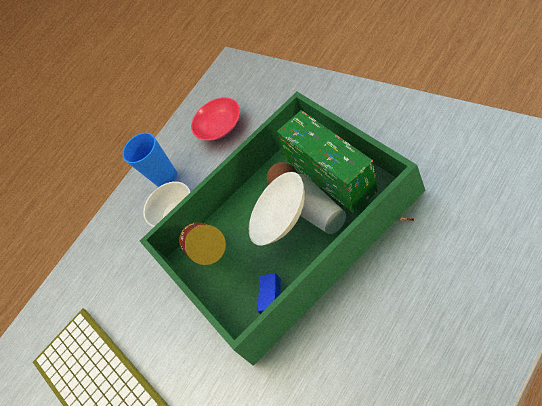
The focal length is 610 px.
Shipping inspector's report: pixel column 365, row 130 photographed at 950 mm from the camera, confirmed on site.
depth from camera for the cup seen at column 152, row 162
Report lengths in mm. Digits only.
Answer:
991
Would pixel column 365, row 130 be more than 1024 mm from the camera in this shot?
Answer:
no
